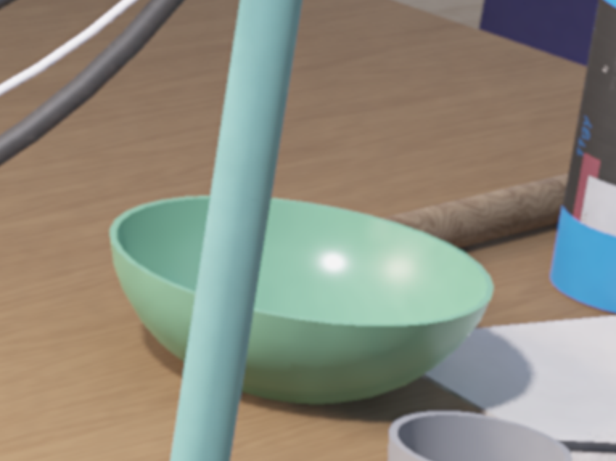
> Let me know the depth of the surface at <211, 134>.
I'd estimate 2.43m.
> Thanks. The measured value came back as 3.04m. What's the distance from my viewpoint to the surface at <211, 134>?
The camera is 3.04m from the surface at <211, 134>.
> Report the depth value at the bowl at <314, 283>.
That's 2.65m.
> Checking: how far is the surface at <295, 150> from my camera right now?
That's 3.03m.
